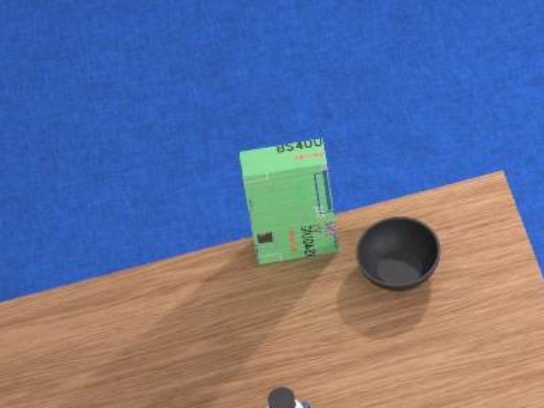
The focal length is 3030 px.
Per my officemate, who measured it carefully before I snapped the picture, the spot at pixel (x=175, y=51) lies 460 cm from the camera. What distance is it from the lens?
460 cm
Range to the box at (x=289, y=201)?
roughly 344 cm
